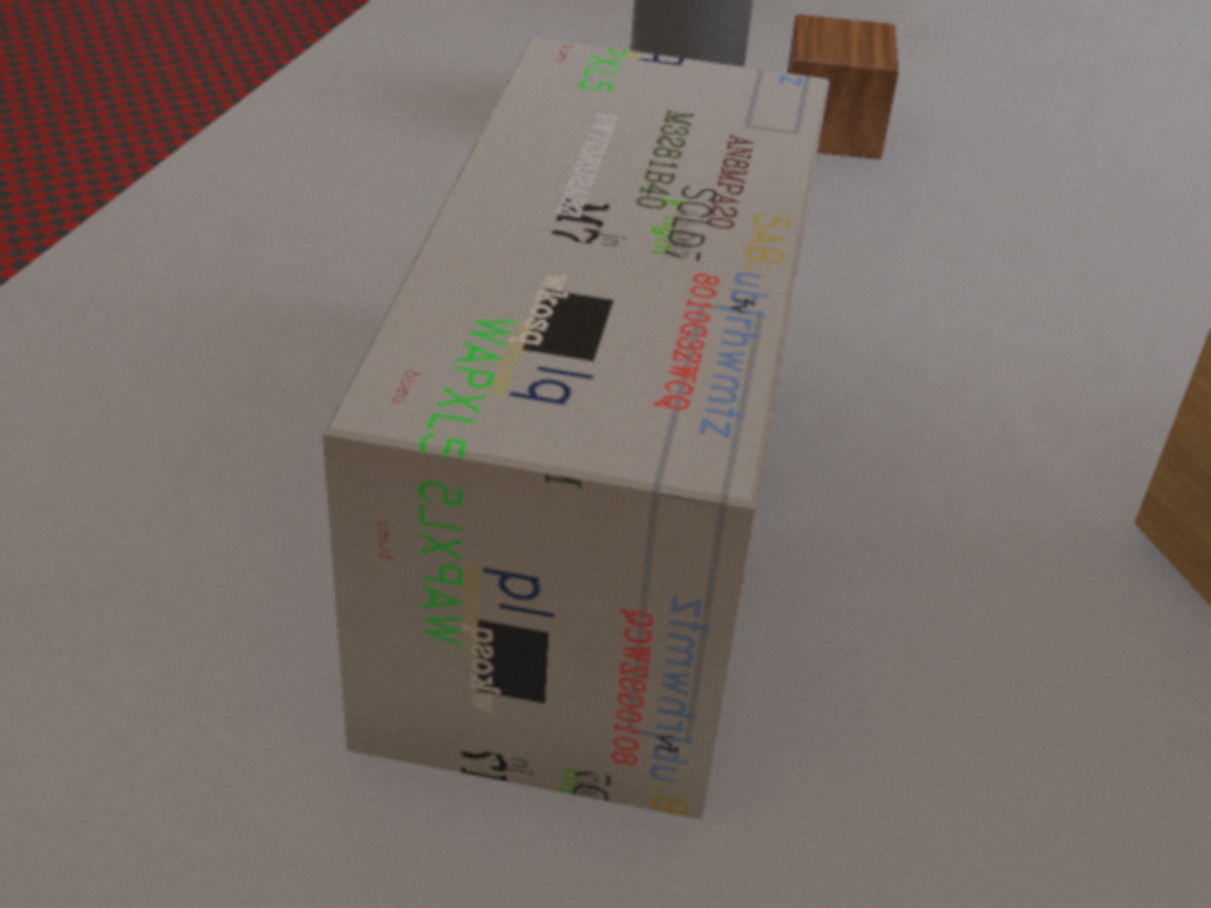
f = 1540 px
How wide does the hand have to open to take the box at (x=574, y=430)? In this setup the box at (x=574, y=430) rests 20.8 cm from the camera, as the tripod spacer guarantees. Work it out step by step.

Distance ≈ 20.8 cm, as given
Opposite edges: (353, 378), (765, 449)
Size in the image = sqrt((765 - 353)^2 + (449 - 378)^2) = 418 px
Physical size = distance * size in the image / focal length = 20.8 * 418 / 1540 = 5.6 cm
